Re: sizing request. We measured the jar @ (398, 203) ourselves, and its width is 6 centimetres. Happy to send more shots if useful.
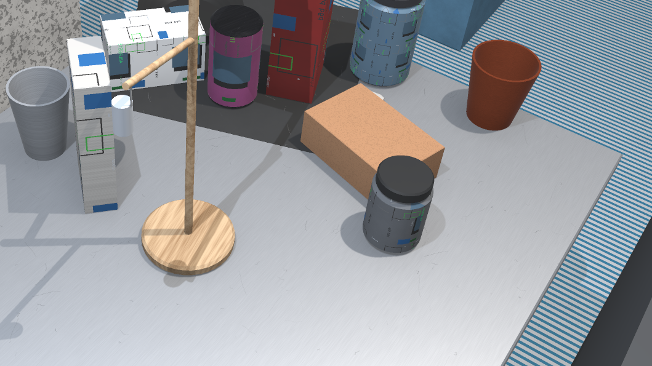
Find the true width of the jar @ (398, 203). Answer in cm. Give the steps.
Real span = 6.0 cm (your figure)
No estimate is needed, so the answer is 6.0 cm.
